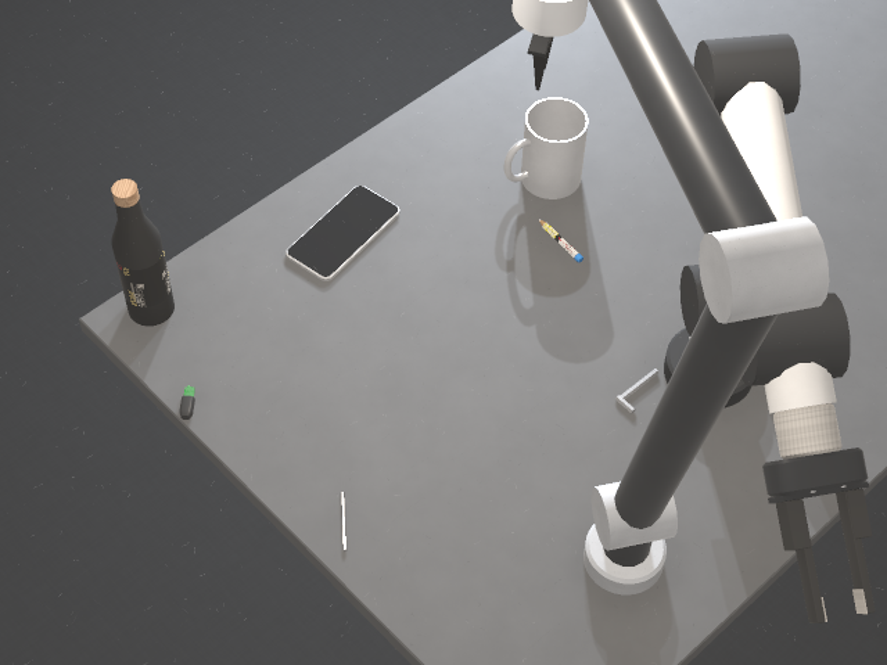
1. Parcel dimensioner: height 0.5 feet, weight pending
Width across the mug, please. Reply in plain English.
About 0.3 feet across.
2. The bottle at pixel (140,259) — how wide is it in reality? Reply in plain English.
Something like 0.2 feet.
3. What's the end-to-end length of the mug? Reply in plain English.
That's around 0.4 feet.
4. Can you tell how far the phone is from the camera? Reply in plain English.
Depth: 6.8 feet.
